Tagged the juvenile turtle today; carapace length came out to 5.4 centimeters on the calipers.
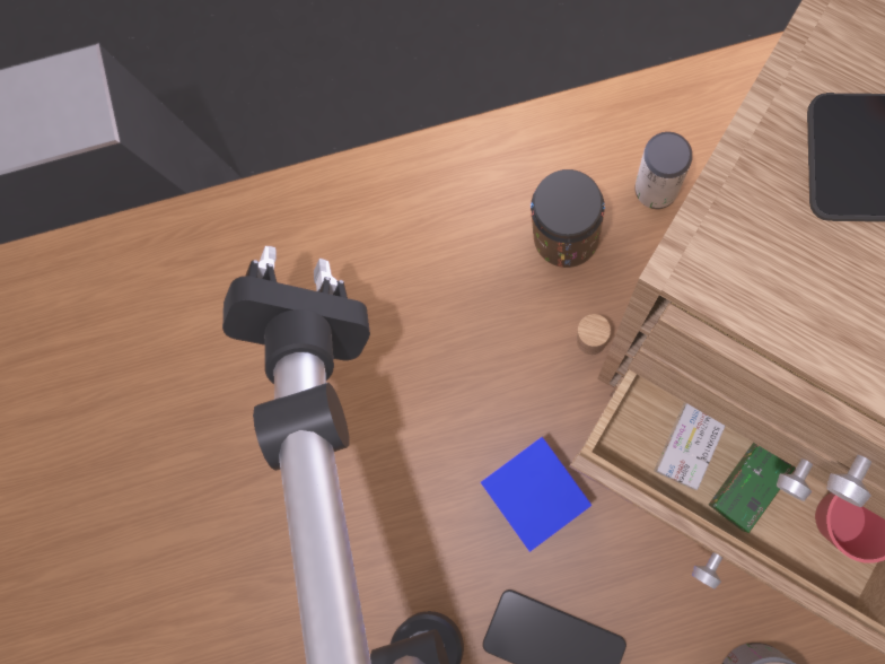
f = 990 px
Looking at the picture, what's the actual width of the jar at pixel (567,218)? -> ~7.5 centimeters
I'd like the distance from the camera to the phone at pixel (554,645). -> ~110.2 centimeters
